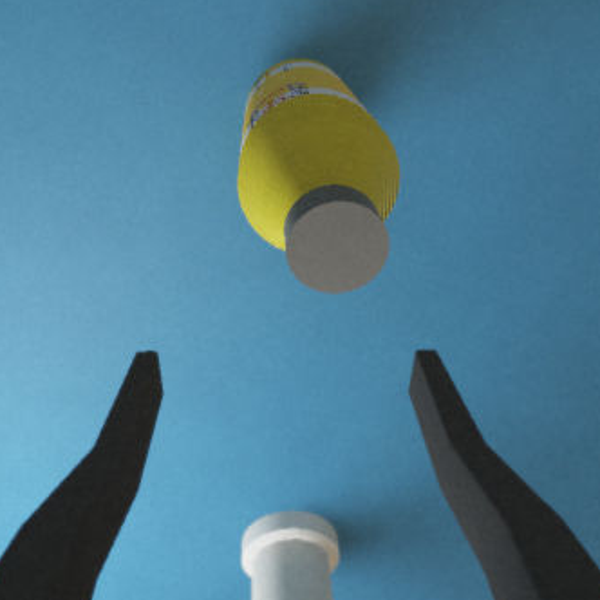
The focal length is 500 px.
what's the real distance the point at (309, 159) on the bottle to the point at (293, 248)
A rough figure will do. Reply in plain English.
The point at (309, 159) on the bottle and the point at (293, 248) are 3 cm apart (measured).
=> In the real scene, the point at (309, 159) on the bottle and the point at (293, 248) are separated by 3 cm, point to point.
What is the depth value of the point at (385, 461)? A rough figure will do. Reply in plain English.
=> In camera coordinates, the point at (385, 461) has a depth of 41 cm.
